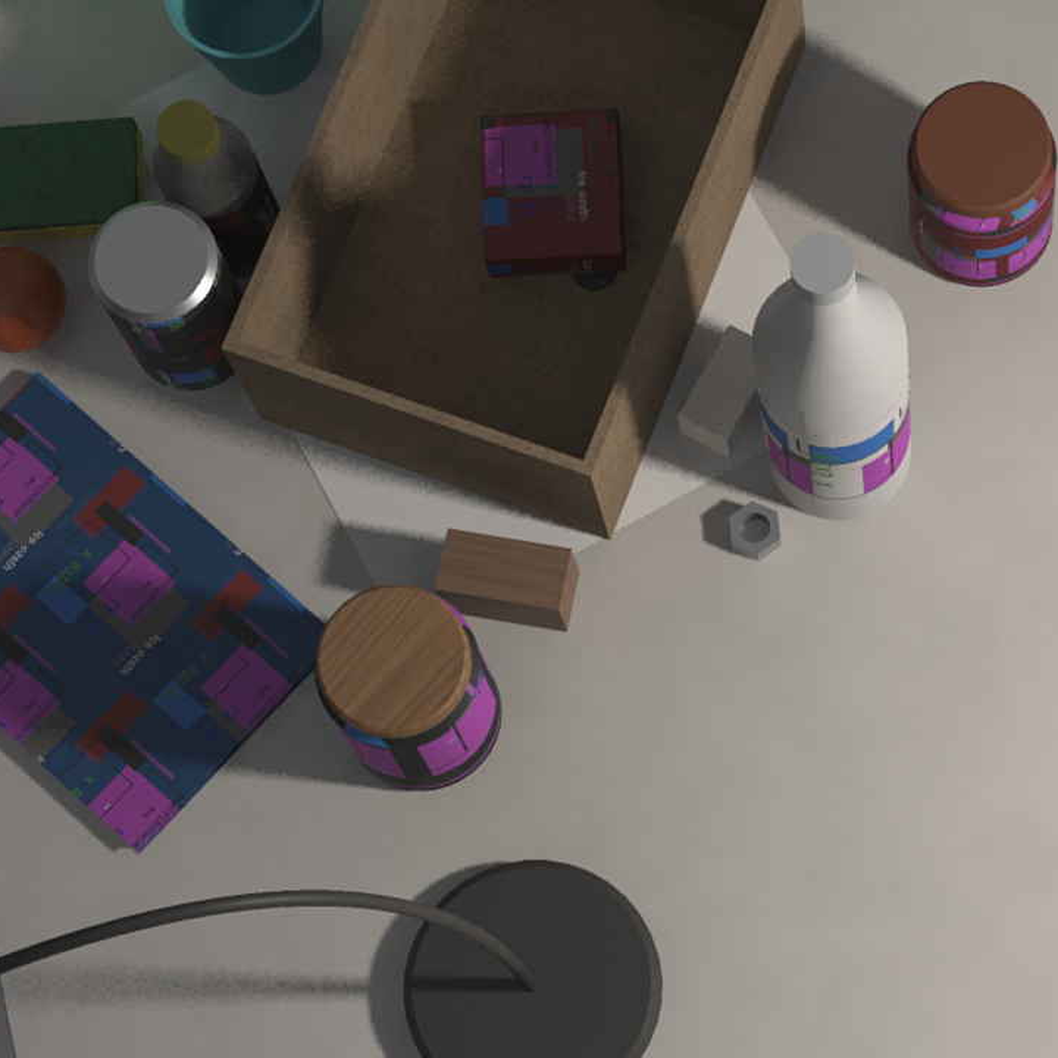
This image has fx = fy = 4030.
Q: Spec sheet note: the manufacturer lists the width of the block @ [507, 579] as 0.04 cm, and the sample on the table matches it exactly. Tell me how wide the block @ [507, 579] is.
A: About 0.04 metres, going by the photo. Is 0.04 cm a typo?
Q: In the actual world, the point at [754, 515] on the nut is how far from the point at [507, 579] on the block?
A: 0.14 metres
